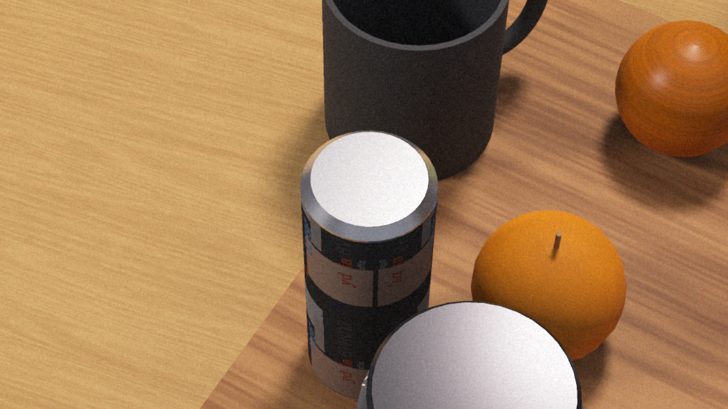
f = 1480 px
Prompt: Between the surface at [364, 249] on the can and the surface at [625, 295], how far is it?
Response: 0.148 metres

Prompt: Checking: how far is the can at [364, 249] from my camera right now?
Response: 0.559 metres

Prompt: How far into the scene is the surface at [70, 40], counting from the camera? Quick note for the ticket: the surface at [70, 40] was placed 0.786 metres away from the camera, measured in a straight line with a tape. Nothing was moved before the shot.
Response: 0.786 metres

